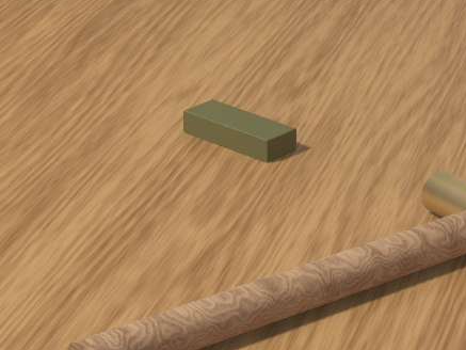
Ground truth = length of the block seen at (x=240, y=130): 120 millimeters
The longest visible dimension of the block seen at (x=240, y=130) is 120 millimeters.
